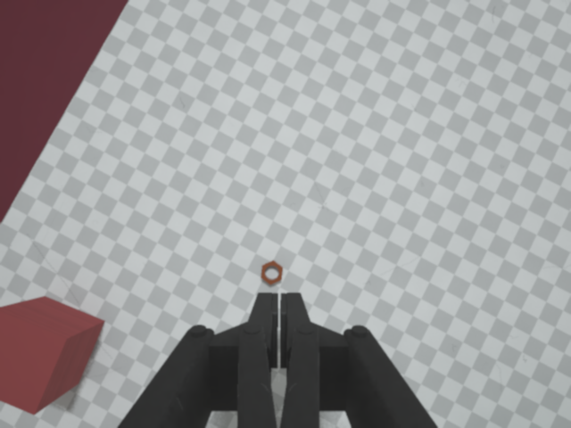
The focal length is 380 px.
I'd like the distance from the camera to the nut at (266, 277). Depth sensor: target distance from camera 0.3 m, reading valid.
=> 0.3 m
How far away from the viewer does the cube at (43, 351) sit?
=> roughly 0.253 m
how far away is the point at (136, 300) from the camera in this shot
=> roughly 0.308 m
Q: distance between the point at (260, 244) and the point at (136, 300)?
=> roughly 0.111 m
